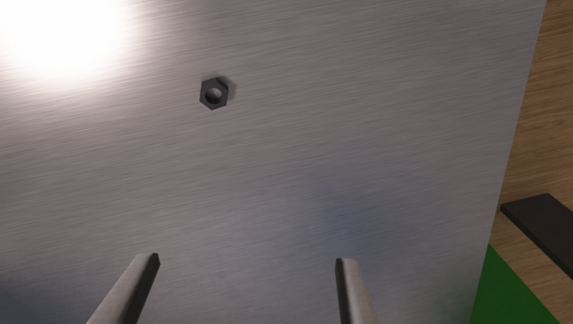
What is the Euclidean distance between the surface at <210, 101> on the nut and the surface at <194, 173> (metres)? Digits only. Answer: 0.093
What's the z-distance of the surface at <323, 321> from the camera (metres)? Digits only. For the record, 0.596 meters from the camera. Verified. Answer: 0.596
